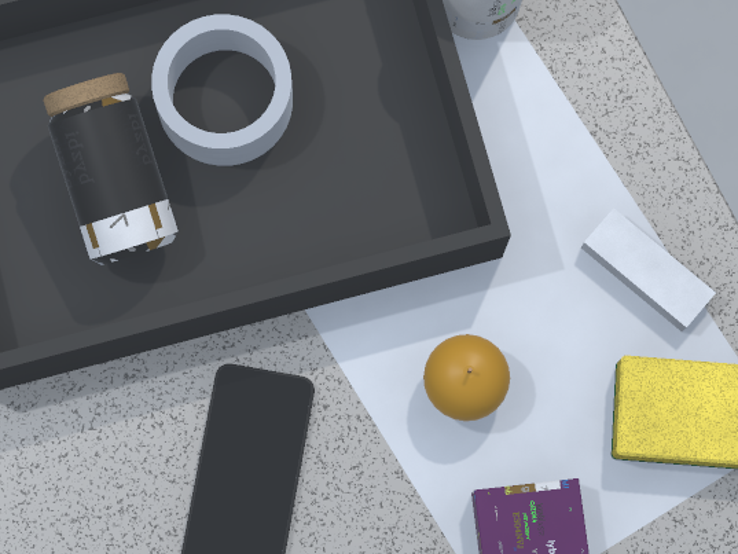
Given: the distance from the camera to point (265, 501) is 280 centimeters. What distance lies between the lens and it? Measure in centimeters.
The depth is 280 centimeters.
